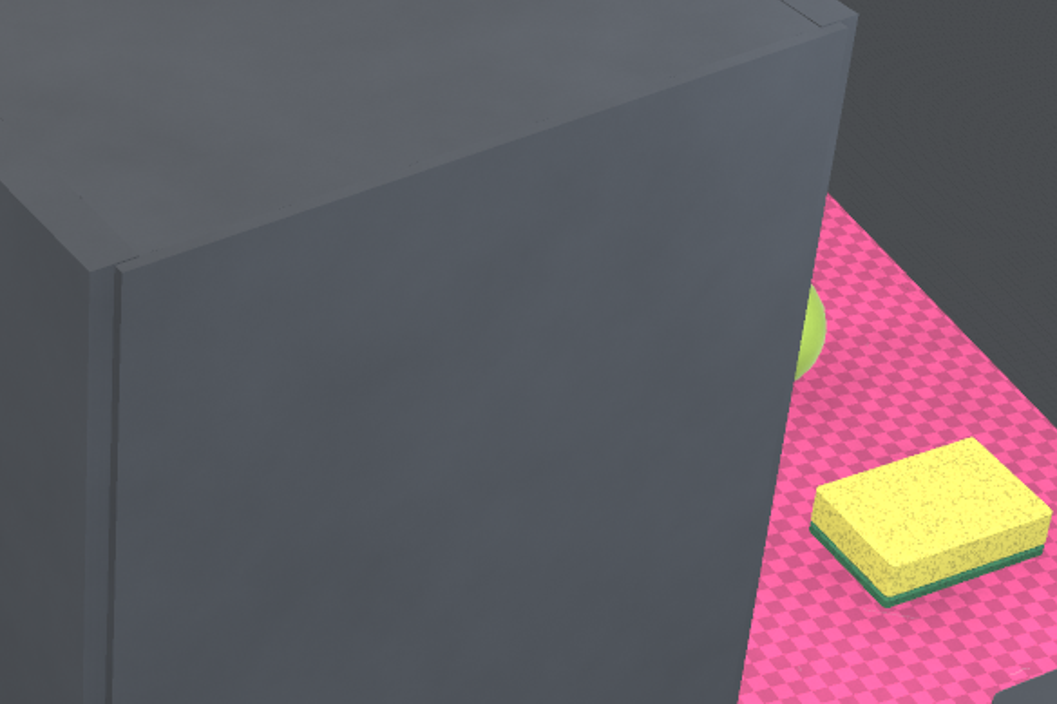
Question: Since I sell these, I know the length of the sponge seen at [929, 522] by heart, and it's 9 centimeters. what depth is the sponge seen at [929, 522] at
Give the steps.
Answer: True size ≈ 9.0 cm (your figure)
Edge pixels: (833, 554), (1026, 487)
Size in pixels = √((1026 - 833)² + (554 - 487)²) = 204 px
Focal length ≈ 2920 px
Distance from the camera = focal length × true size / size in pixels = 2920 × 9.0 / 204 = 128.8 cm
